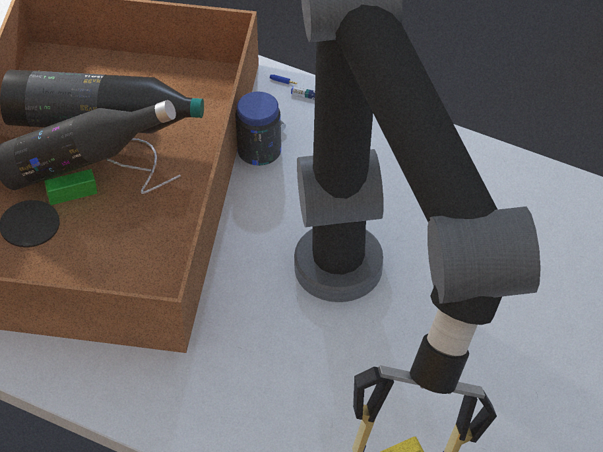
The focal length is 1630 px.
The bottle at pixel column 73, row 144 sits 2.45 m from the camera.
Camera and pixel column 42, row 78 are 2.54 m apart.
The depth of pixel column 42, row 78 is 2.54 m.
